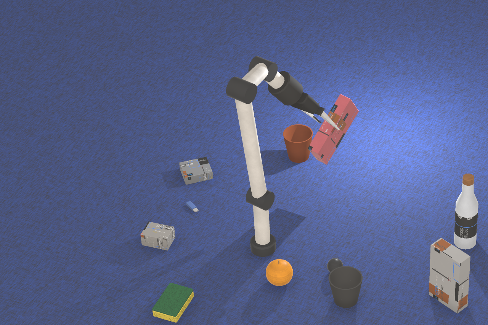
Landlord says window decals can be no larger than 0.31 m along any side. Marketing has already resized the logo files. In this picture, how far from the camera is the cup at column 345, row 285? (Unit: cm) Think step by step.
Real size ≈ 10.9 cm
Opposite edges: (345, 266), (345, 307)
Size in the image = 307 − 266 = 41 px
Focal length ≈ 1490 px
Distance from the camera = focal length × real size / size in the image = 1490 × 10.9 / 41 = 396.1 cm
